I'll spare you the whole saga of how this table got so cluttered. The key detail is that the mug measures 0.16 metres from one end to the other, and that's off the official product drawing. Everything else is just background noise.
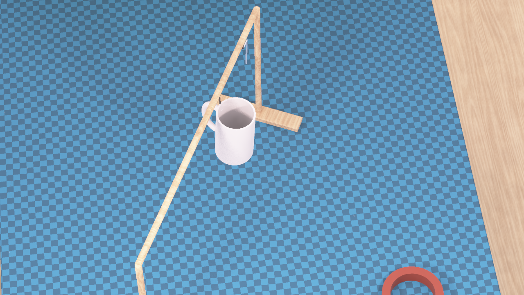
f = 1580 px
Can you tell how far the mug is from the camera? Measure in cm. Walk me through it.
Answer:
Physical size ≈ 16.0 cm (your figure)
Opposite edges: (228, 164), (232, 97)
Apparent size = √((232 − 228)² + (164 − 97)²) = 67 px
Depth = focal length × physical size ÷ apparent size = 1580 × 16.0 ÷ 67 = 377.3 cm
